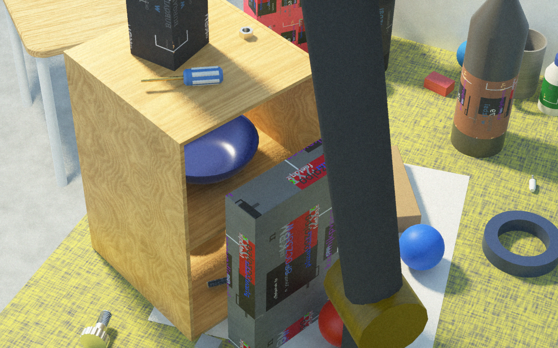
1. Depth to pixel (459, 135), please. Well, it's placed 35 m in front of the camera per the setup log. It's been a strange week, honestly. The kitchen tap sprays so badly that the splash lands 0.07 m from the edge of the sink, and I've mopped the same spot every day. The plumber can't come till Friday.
35 m can't be right. It looks like about 1.68 m.
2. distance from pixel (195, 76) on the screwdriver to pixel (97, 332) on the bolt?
0.38 m.
